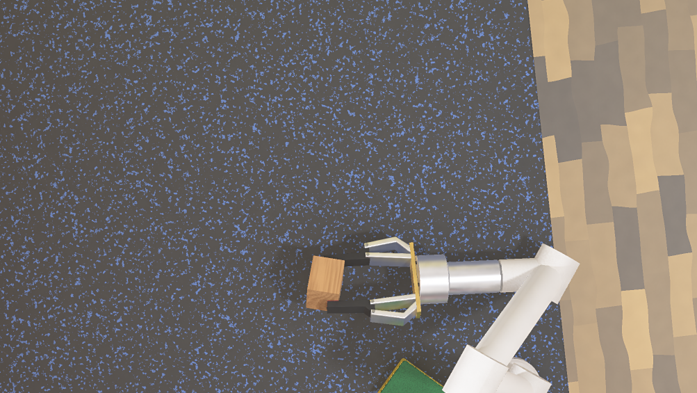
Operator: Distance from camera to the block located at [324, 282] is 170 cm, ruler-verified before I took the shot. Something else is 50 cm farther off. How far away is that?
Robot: 220 cm
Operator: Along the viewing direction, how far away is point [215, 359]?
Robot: 178 cm
